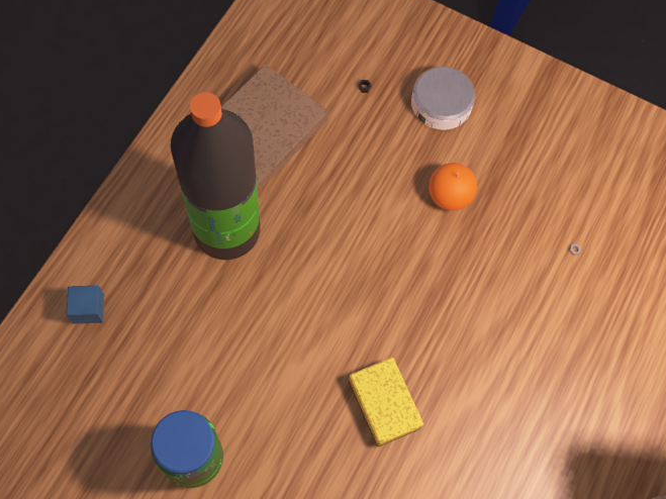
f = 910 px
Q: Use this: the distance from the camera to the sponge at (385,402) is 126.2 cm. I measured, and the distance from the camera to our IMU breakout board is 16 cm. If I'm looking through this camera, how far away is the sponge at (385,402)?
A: 126.2 cm.
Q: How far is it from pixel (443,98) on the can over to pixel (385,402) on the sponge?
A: 49.7 cm.
